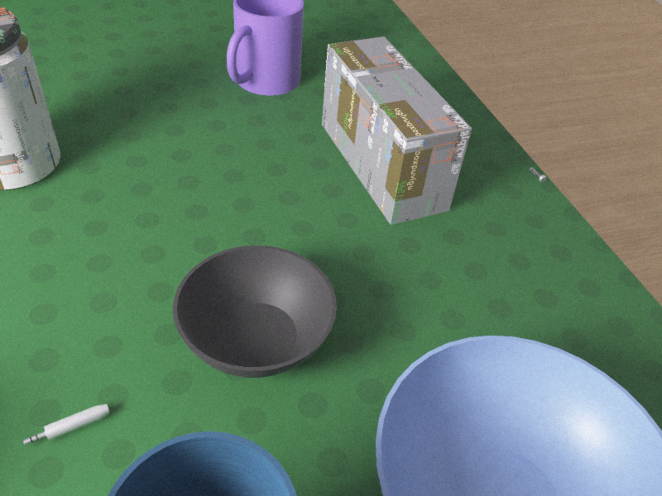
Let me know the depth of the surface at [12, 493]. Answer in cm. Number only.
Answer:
38.6
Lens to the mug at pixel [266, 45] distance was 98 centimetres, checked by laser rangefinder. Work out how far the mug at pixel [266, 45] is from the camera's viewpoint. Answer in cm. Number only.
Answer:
98
